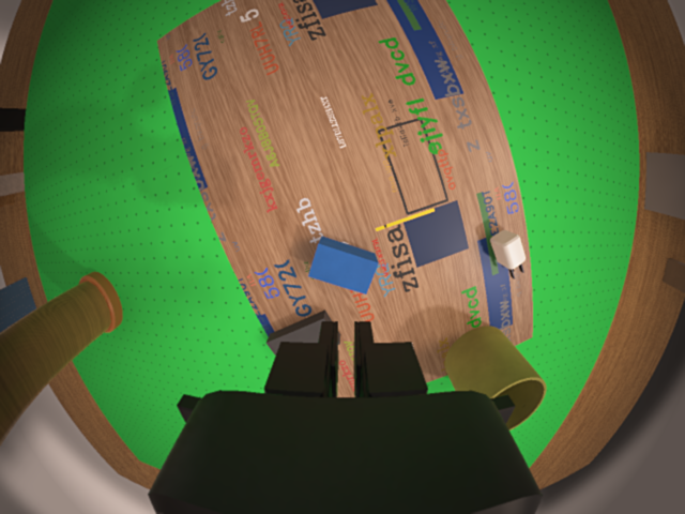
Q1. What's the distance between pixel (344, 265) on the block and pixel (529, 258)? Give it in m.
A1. 0.211

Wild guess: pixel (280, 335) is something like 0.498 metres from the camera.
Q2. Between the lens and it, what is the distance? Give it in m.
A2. 0.262

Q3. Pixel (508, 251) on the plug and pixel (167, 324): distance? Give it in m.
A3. 0.397

